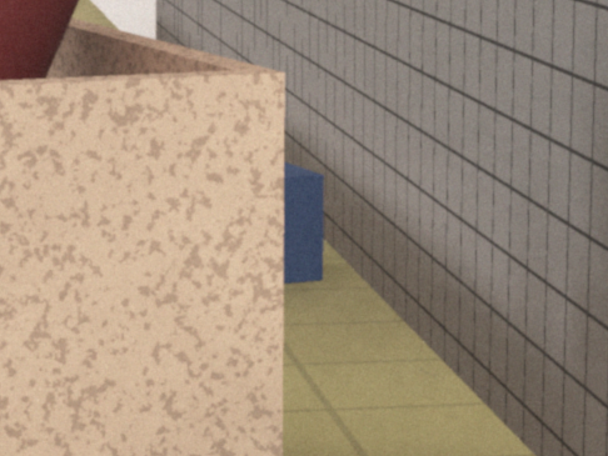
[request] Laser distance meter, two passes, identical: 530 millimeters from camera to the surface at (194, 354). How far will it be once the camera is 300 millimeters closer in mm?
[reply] 230 millimeters
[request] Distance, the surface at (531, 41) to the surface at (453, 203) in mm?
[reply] about 170 millimeters
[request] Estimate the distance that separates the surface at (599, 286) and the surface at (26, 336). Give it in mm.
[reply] about 469 millimeters
